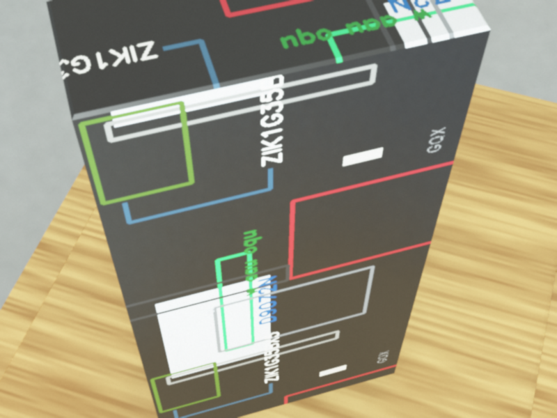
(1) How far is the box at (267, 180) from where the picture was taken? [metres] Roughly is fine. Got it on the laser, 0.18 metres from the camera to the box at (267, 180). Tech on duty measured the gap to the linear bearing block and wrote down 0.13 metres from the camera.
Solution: The z-distance from the camera to the box at (267, 180) is 0.18 metres.
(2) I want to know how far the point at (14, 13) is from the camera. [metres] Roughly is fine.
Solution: Measured from the camera, the point at (14, 13) is 1.84 metres away.
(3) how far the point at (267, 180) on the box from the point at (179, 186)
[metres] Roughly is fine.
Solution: Going straight from the point at (267, 180) on the box to the point at (179, 186) covers 0.02 metres.
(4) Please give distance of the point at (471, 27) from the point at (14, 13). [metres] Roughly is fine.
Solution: From the point at (471, 27) to the point at (14, 13) it is 1.82 metres.
